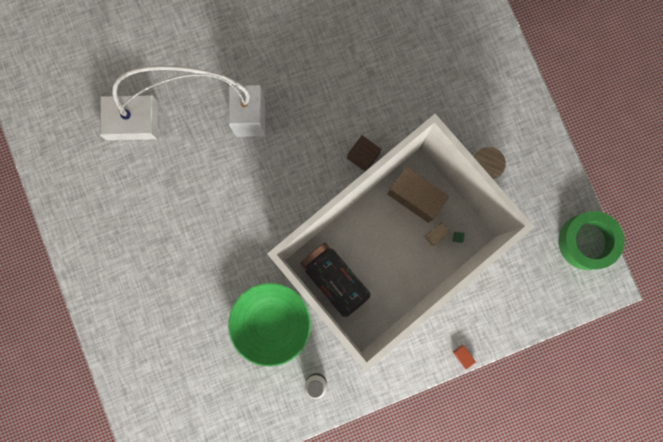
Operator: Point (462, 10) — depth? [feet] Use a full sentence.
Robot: The depth of point (462, 10) is 4.8 feet.
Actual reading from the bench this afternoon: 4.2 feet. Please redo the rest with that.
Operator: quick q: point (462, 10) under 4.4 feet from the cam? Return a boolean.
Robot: True
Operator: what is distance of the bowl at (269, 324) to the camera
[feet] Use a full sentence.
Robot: Along the camera's viewing axis, the bowl at (269, 324) is 4 feet out.
